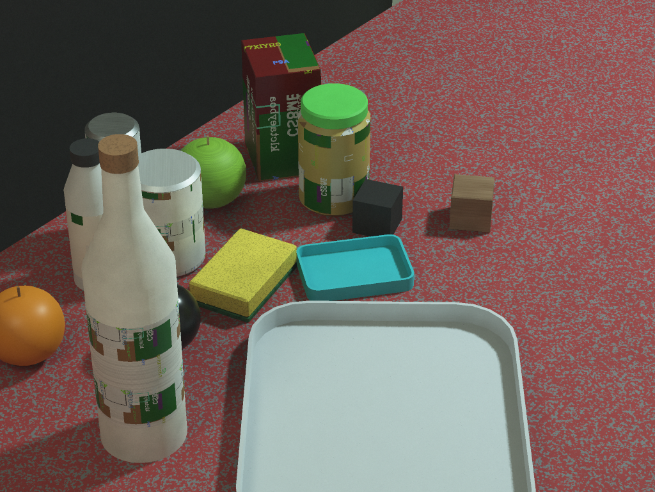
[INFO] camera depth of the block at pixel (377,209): 1.63 m
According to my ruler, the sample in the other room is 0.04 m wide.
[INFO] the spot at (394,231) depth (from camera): 1.66 m
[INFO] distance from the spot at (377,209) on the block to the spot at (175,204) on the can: 0.21 m
